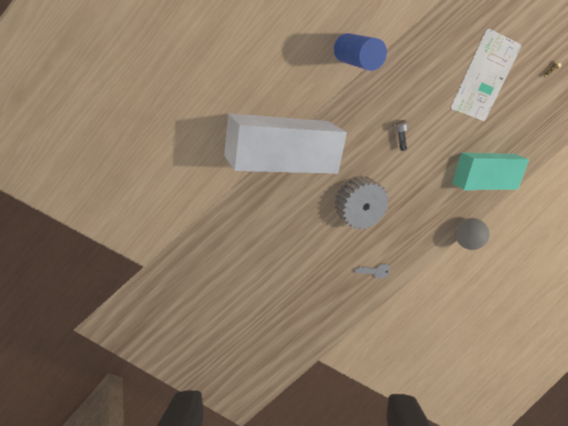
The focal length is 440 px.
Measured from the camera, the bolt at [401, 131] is 45.6 centimeters away.
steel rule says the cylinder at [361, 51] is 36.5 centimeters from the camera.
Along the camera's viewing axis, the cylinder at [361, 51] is 36.5 centimeters out.
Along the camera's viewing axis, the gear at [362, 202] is 46.7 centimeters out.
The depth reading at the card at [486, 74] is 47.5 centimeters.
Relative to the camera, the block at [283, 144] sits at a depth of 38.6 centimeters.
